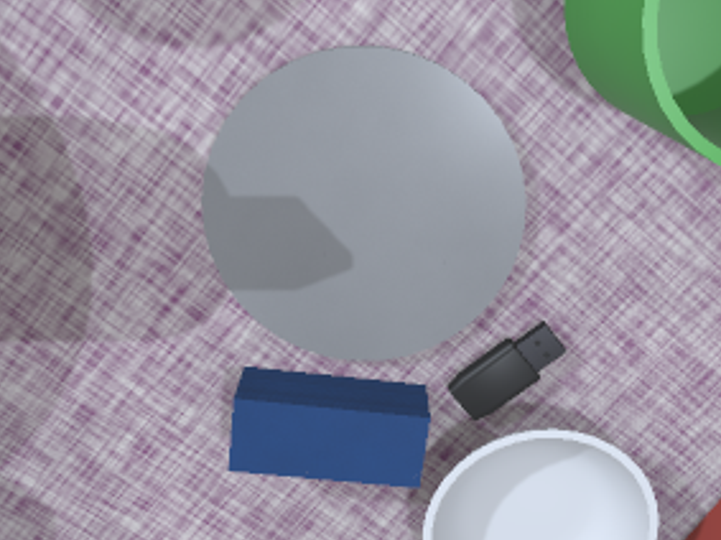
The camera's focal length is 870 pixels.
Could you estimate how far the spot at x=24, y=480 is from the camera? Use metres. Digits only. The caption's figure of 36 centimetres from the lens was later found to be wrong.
0.301
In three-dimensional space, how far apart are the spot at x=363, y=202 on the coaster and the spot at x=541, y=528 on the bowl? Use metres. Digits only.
0.133
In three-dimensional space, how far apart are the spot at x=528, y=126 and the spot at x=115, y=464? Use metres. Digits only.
0.175
